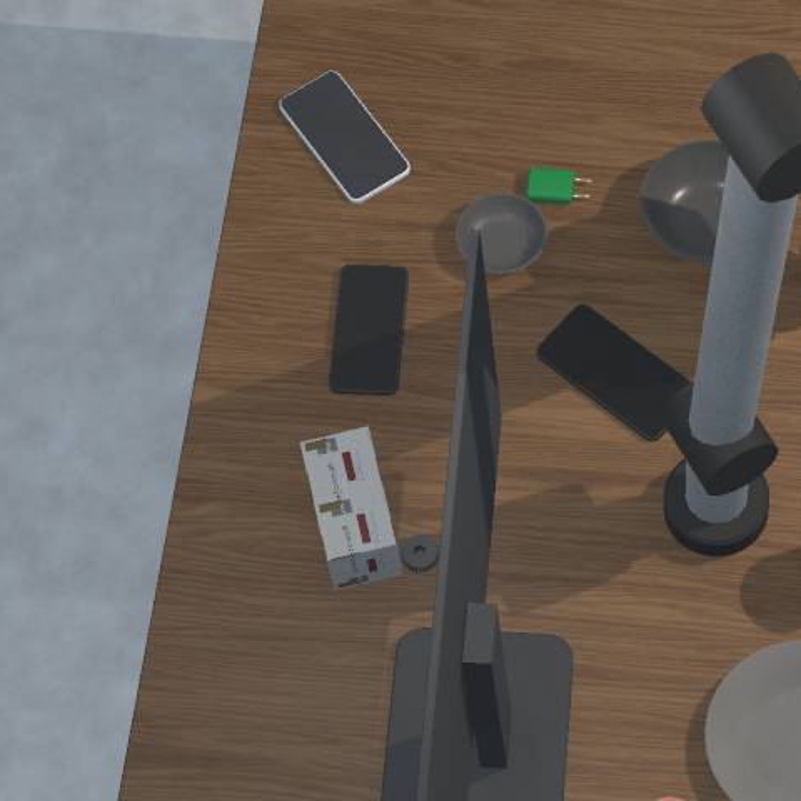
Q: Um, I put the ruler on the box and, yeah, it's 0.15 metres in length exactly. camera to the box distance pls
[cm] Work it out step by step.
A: Real size ≈ 15.0 cm (given)
Opposite edges: (333, 434), (368, 581)
Size in pixels = √((368 - 333)² + (581 - 434)²) = 151 px
Focal length ≈ 2910 px
Depth = focal length · real size / size in pixels = 2910 · 15.0 / 151 = 289.1 cm
